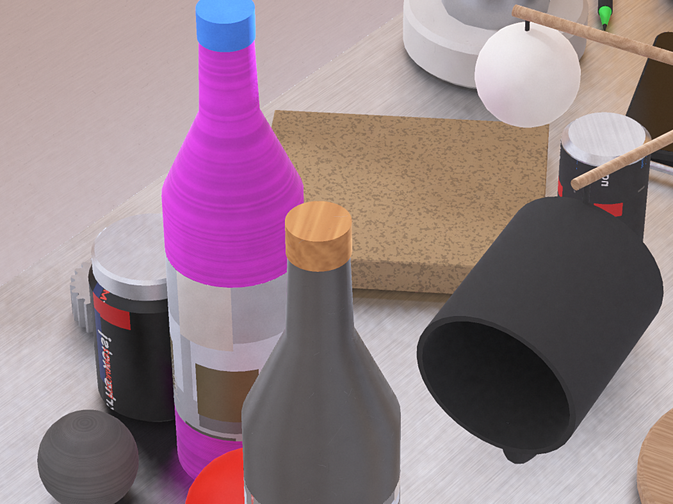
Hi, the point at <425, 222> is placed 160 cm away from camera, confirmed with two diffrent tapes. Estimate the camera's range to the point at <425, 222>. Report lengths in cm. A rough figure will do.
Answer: 160 cm
